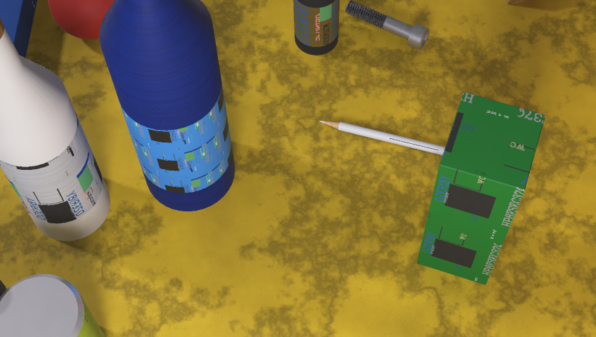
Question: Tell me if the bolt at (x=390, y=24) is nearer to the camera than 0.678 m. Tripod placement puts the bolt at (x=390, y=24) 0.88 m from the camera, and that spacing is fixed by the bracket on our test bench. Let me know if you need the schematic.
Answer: No

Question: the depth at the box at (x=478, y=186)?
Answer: 0.648 m

